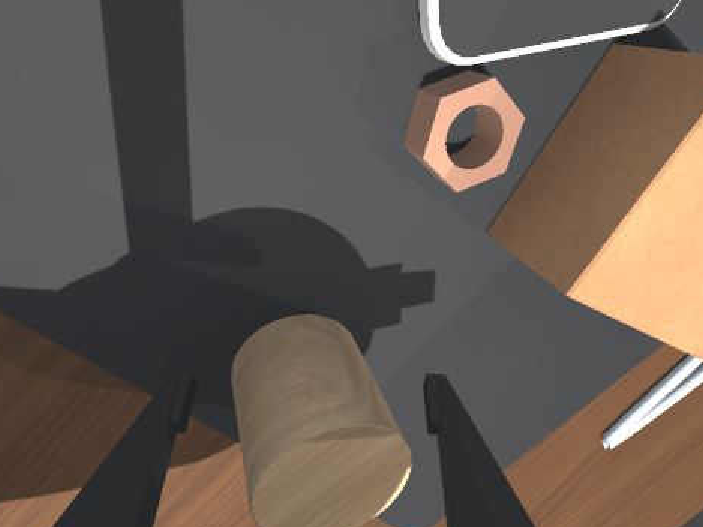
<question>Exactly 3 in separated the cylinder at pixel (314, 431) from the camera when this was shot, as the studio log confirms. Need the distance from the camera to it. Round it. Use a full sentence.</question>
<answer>The depth of the cylinder at pixel (314, 431) is 3 in.</answer>
